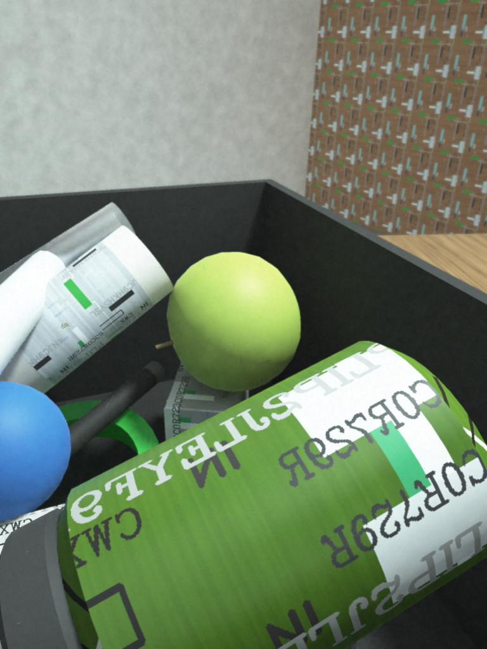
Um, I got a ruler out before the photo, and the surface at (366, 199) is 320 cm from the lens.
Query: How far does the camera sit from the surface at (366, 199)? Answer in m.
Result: The surface at (366, 199) is at a depth of 3.2 m.
